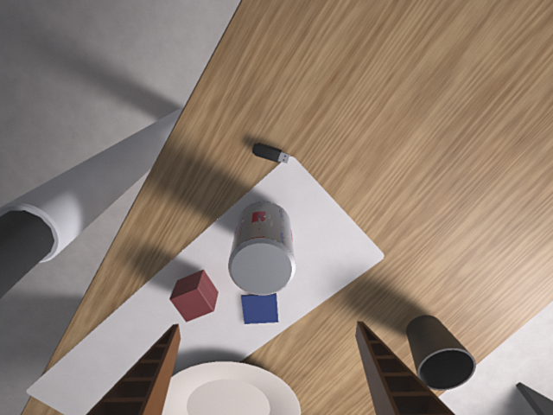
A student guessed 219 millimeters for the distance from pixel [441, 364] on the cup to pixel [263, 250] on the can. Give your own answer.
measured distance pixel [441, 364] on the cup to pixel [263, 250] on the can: 365 millimeters
